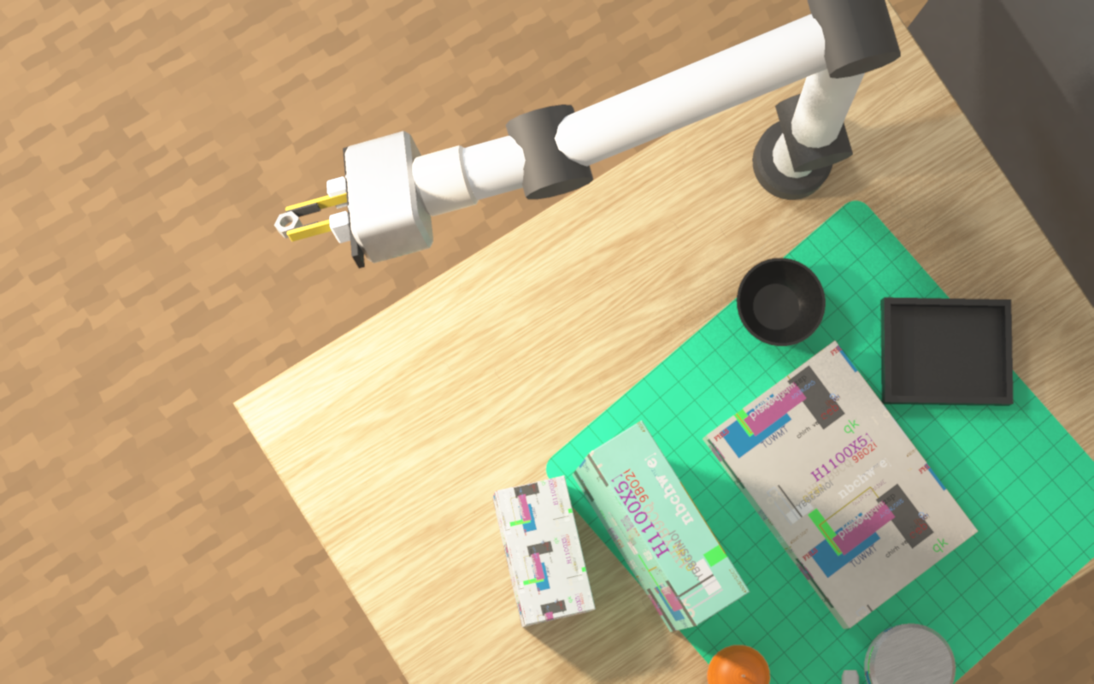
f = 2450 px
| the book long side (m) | 0.23 |
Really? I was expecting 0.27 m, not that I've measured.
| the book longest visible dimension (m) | 0.23 |
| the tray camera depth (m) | 2.47 |
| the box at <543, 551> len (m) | 0.13 |
